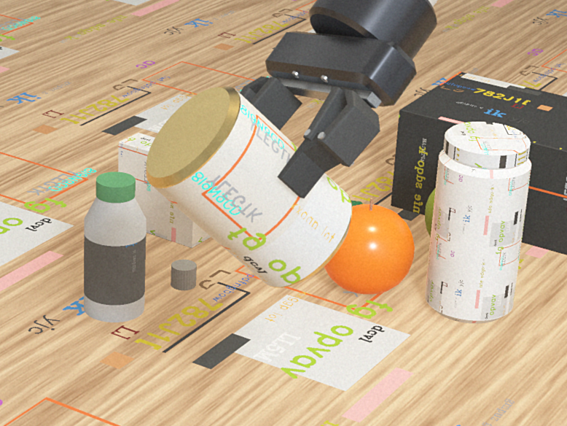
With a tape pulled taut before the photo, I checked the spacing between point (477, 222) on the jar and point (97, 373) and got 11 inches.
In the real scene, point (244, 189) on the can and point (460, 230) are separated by 13 inches, point to point.
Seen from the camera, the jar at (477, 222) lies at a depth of 44 inches.
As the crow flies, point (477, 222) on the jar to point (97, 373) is 11 inches.
